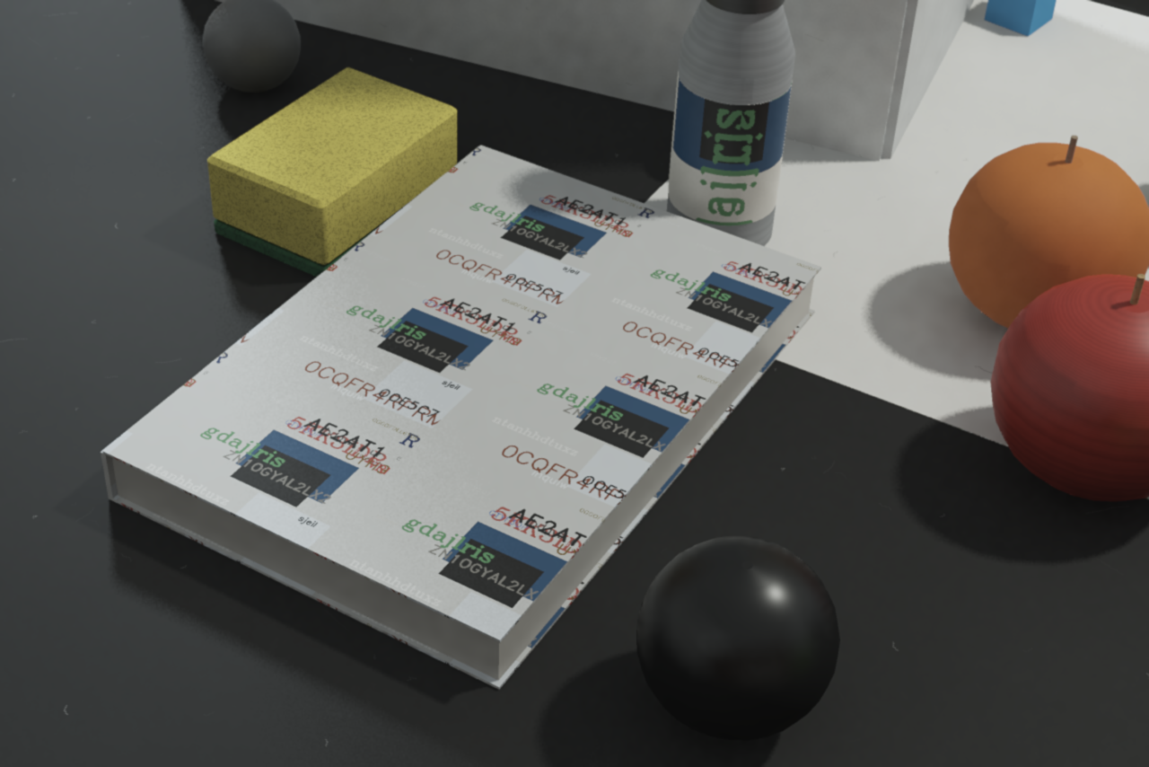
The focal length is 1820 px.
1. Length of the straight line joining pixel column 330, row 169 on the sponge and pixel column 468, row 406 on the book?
0.132 m
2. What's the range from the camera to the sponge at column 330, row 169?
0.676 m
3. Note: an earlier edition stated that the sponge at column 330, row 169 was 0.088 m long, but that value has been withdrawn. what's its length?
0.093 m
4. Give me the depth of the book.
0.594 m
